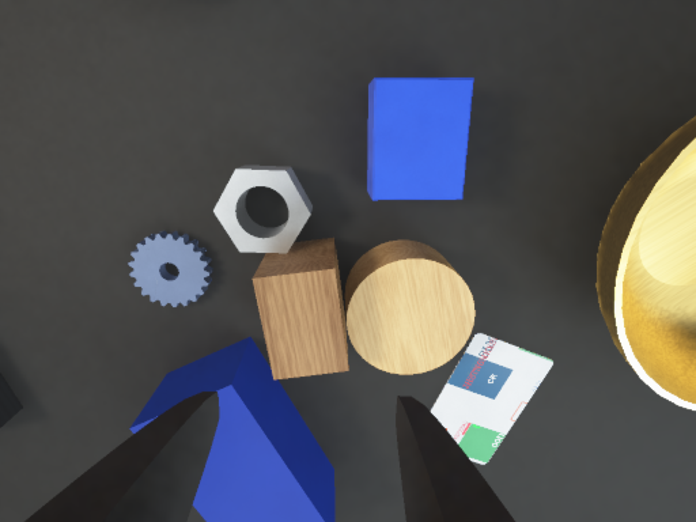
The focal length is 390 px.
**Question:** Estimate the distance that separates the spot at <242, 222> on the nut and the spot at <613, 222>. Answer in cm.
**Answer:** 16.5 cm

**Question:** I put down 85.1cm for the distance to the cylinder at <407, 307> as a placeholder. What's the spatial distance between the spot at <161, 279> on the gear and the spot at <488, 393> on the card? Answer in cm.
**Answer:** 20.1 cm

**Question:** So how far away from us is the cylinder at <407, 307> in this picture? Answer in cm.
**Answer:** 18.4 cm

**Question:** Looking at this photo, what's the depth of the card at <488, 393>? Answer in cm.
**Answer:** 23.8 cm

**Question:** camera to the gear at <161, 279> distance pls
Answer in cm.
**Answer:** 20 cm

